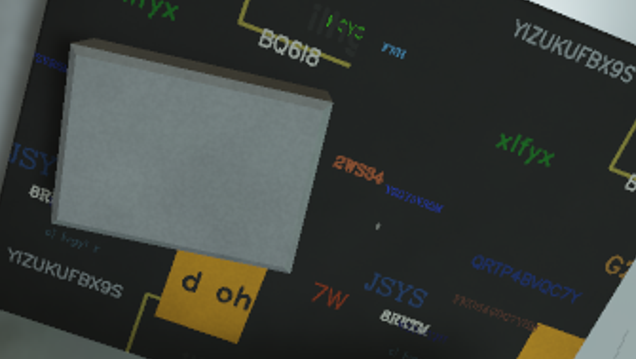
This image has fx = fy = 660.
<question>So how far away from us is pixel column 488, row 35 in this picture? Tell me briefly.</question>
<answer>131 millimeters from the camera.</answer>
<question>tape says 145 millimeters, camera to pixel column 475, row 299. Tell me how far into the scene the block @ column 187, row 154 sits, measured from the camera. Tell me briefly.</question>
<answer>That's 115 millimeters.</answer>
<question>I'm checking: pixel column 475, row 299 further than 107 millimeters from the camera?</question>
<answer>Yep.</answer>
